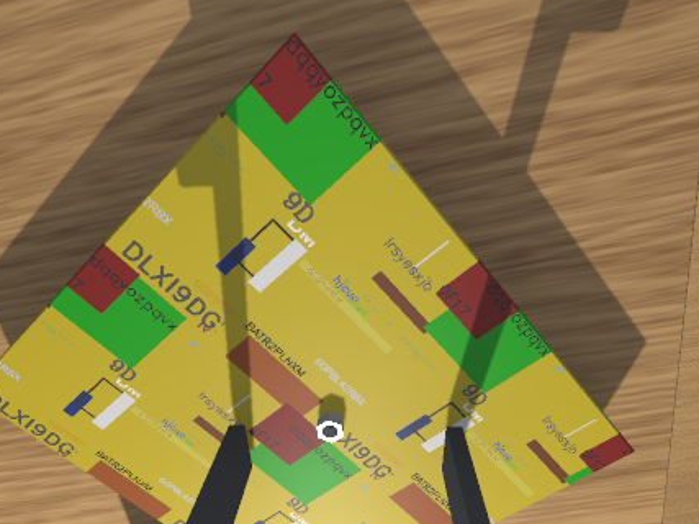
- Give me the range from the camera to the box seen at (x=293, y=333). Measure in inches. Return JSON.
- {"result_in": 5.4}
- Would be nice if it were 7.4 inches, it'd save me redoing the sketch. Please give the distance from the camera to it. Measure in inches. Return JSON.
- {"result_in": 5.4}
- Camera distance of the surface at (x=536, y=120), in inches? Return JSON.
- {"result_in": 5.1}
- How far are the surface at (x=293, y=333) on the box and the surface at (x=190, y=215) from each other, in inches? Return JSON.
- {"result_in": 2.1}
